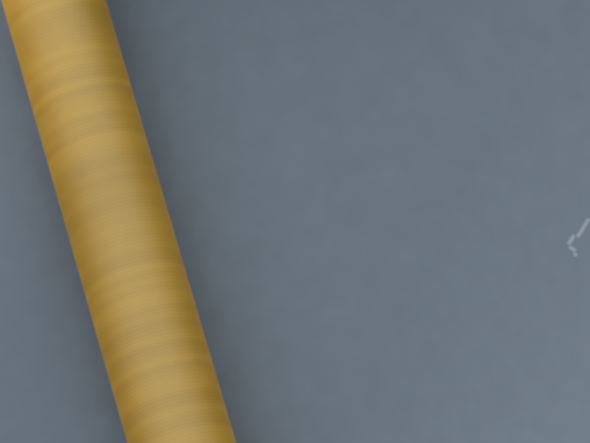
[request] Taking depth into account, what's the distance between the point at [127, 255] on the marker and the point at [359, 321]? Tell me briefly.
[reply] Roughly 0.035 m.
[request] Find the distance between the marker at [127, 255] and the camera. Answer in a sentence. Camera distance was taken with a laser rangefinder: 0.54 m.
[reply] It's 0.54 m away.
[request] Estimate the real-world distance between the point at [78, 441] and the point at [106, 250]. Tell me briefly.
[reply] 0.027 m
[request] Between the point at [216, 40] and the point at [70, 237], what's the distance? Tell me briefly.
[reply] 0.039 m
